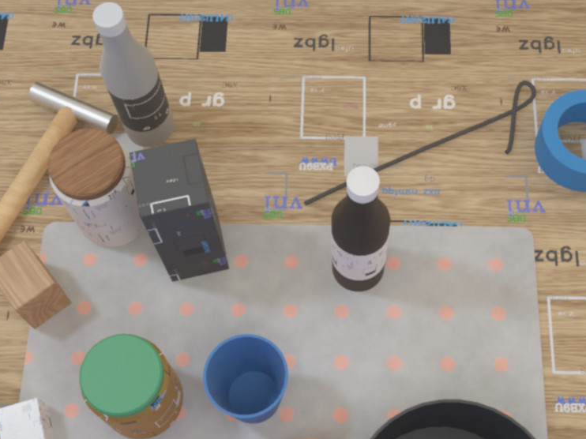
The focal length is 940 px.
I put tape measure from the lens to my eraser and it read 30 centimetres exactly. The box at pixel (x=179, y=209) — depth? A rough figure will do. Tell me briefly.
The camera is 91 centimetres from the box at pixel (x=179, y=209).

